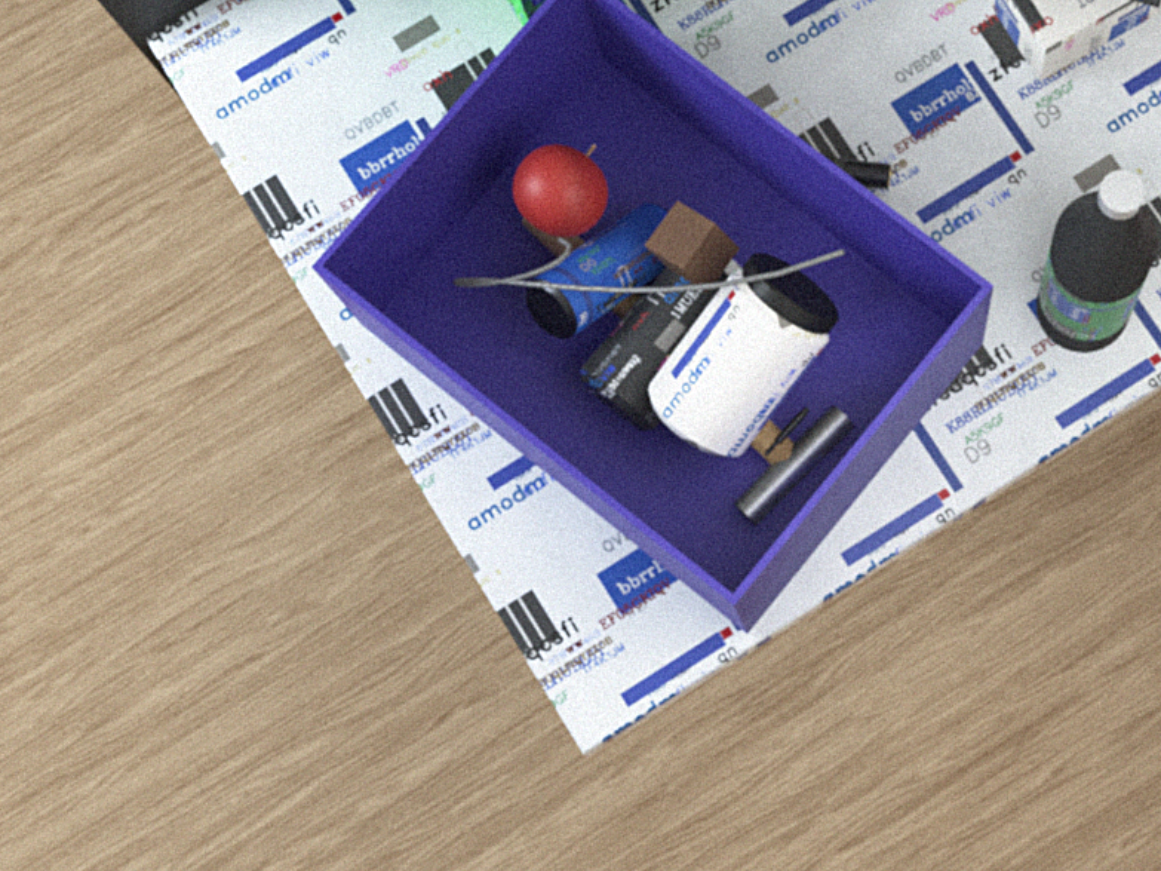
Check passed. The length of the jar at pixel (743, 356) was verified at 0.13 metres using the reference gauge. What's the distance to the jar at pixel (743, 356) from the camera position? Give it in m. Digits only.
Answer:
1.43
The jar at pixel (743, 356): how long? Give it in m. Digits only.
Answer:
0.13
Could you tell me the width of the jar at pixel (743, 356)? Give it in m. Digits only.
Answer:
0.07
